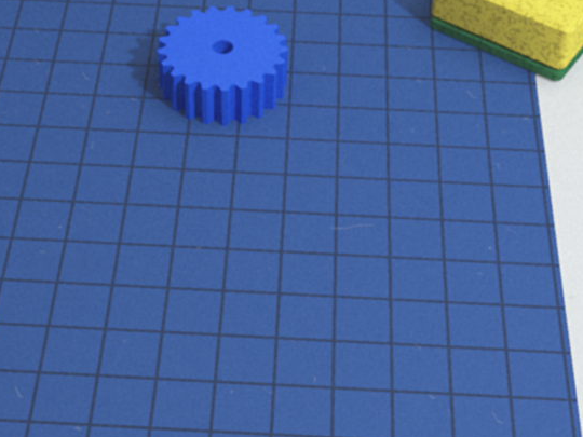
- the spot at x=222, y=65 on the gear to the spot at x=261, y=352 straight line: 12.9 centimetres
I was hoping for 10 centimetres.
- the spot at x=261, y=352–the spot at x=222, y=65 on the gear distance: 12.9 centimetres
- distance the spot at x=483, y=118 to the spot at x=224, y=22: 11.2 centimetres
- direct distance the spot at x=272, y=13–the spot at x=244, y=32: 4.2 centimetres
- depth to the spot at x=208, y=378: 46.2 centimetres
